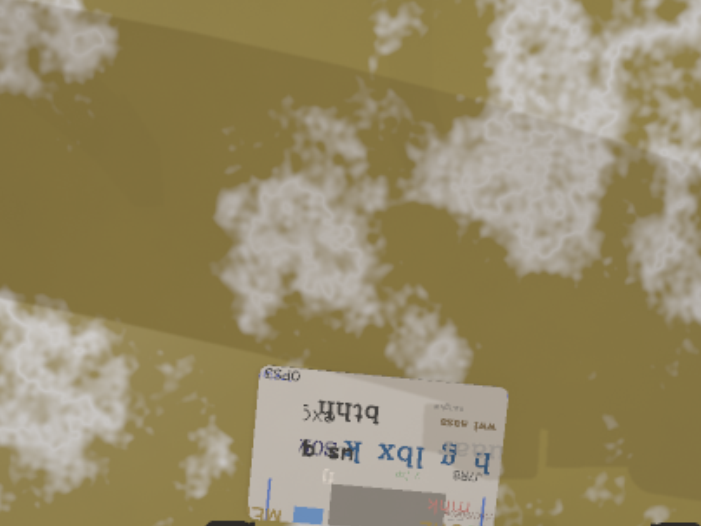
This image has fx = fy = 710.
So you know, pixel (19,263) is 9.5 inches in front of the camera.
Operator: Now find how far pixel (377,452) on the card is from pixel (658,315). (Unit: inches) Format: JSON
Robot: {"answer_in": 4.2}
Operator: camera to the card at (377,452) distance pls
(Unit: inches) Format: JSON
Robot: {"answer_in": 9.4}
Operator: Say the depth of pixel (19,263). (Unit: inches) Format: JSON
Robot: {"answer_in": 9.5}
